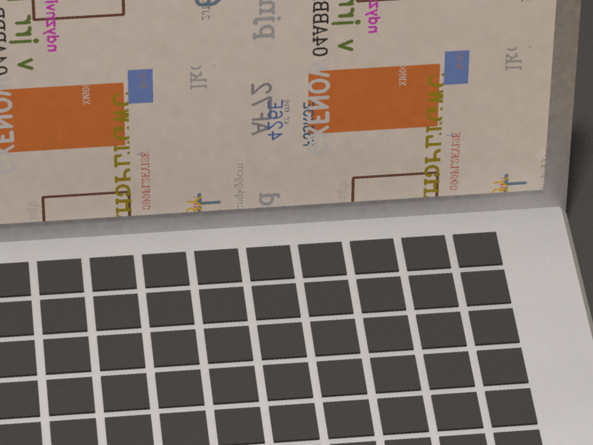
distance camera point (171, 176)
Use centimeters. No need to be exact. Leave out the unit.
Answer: 114
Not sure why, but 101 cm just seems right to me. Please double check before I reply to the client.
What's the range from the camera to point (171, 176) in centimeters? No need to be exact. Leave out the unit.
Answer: 114
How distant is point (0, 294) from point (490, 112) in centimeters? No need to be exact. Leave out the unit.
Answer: 19
